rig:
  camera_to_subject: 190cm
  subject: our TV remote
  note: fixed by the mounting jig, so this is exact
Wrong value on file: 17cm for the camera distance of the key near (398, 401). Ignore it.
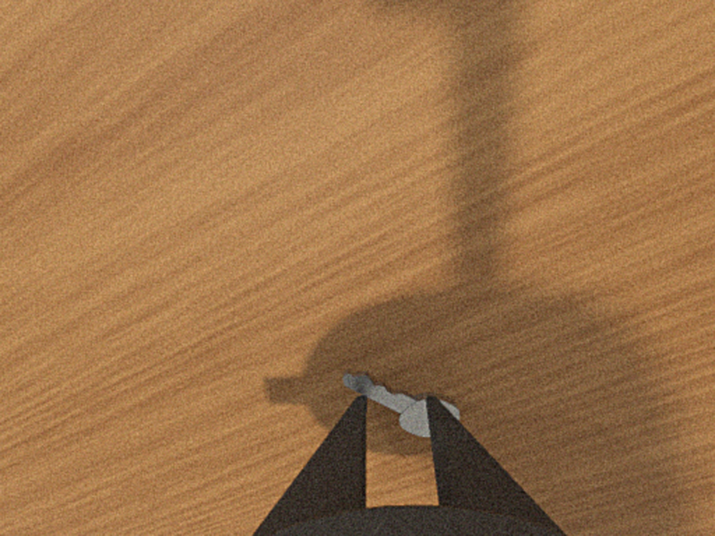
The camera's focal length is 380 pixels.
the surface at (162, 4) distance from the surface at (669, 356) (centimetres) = 17.6
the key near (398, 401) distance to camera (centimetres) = 13.9
